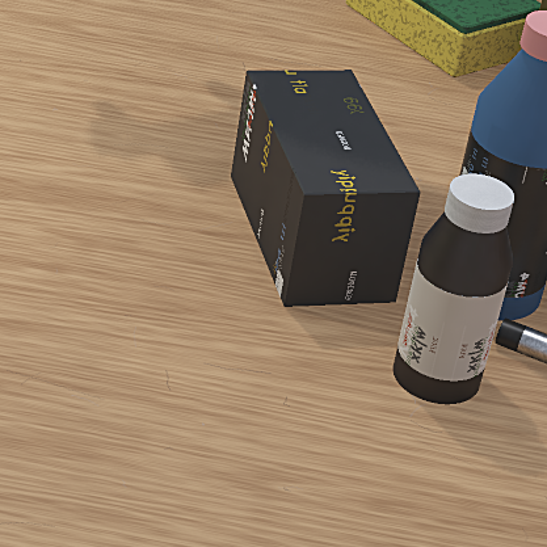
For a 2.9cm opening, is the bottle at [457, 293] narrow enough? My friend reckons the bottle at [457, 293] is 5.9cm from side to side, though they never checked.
No.
